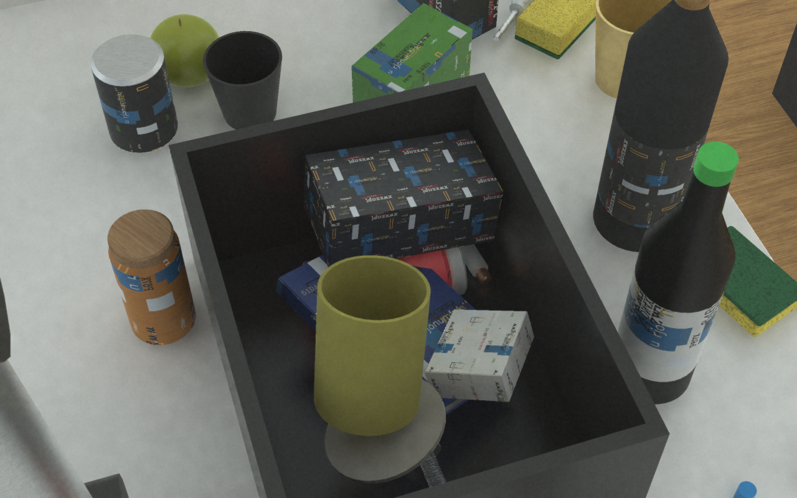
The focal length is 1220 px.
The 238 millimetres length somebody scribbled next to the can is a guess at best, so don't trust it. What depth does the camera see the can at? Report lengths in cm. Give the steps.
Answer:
Physical size: about 12.5 cm
Edges: (121, 35), (150, 151)
Size in the image = sqrt((150 - 121)^2 + (151 - 35)^2) = 120 px
Depth = focal length * physical size / size in the image = 1220 * 12.5 / 120 = 127.1 cm
